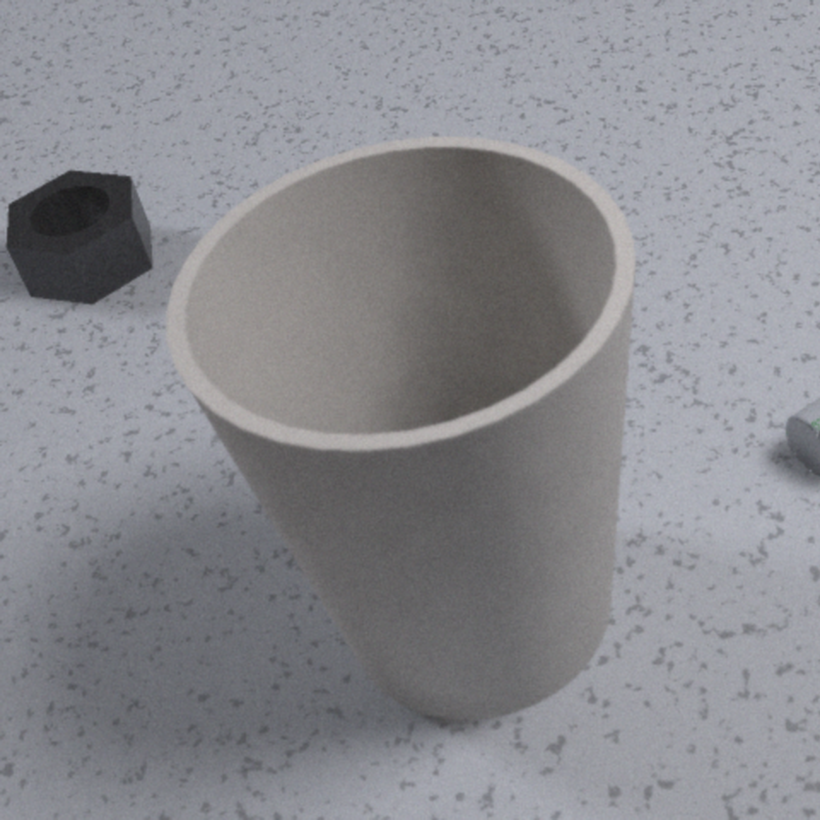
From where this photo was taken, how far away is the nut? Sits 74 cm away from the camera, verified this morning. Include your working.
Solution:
Distance from the camera = 74.0 cm (given)
No estimate is needed, so the answer is 74.0 cm.
